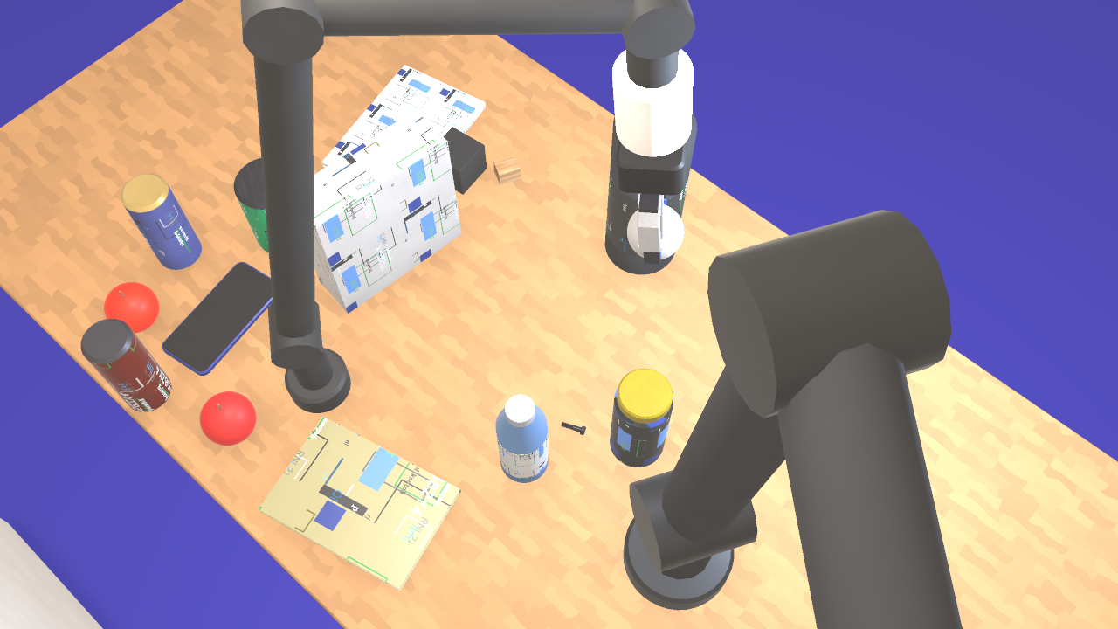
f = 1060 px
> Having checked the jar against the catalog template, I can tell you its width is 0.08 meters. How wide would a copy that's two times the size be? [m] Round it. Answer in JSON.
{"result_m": 0.16}
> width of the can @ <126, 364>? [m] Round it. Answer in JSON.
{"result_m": 0.07}
